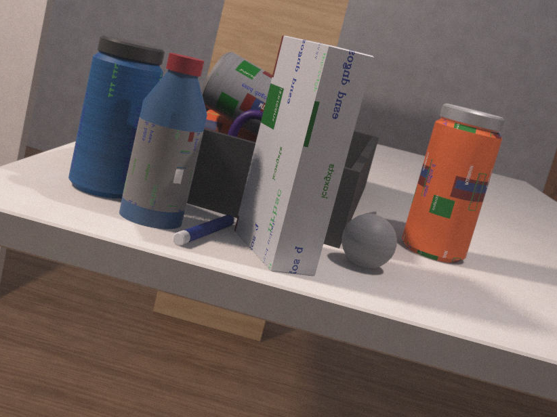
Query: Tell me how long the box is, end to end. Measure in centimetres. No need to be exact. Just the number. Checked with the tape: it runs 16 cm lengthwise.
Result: 16
